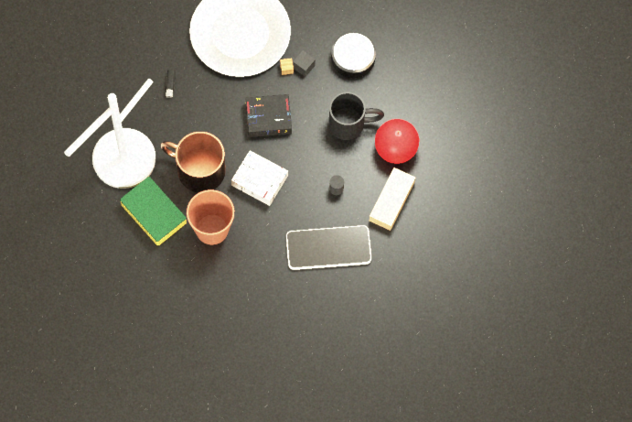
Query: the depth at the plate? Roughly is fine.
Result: ~384 centimetres
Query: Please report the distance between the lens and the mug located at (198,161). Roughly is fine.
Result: ~374 centimetres
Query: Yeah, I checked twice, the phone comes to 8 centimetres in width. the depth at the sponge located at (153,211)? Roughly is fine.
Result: ~401 centimetres
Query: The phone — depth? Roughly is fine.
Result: ~400 centimetres
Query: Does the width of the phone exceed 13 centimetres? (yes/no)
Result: no
